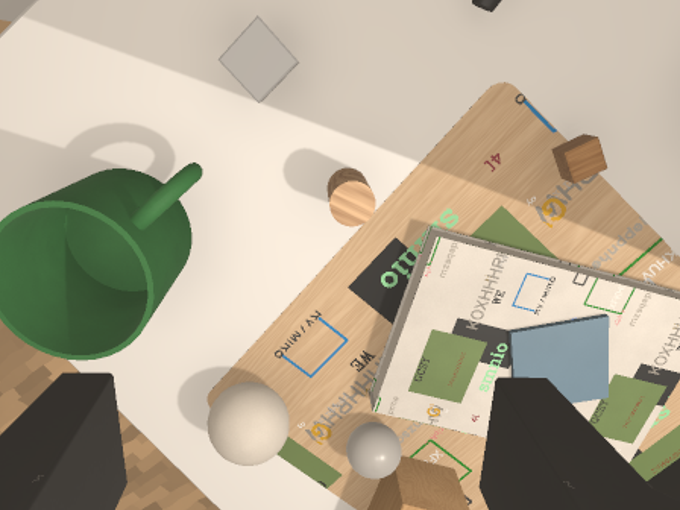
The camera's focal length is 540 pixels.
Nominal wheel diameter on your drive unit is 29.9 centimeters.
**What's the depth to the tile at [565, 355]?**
approx. 36.1 centimeters

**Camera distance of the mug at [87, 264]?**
approx. 35.1 centimeters

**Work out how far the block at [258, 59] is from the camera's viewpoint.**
approx. 29.5 centimeters

